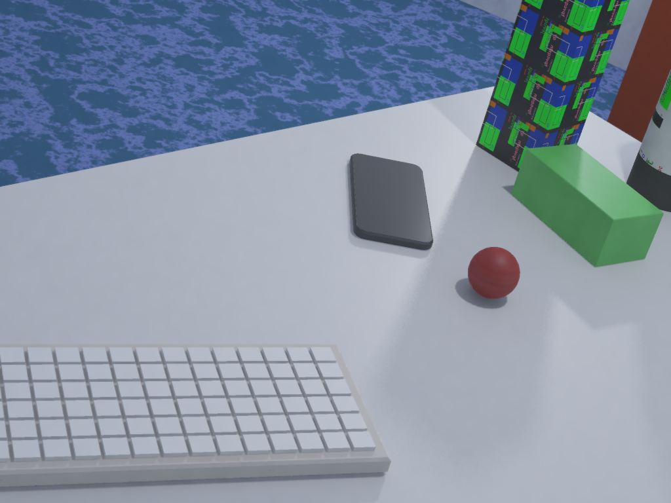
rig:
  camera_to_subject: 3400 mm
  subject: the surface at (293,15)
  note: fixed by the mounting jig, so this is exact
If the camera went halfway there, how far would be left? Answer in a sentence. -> That would be 1700 mm.
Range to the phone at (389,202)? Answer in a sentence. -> The range from the camera to the phone at (389,202) is 1218 mm.
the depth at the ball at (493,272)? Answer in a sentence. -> The camera is separated from the ball at (493,272) by 1102 mm.
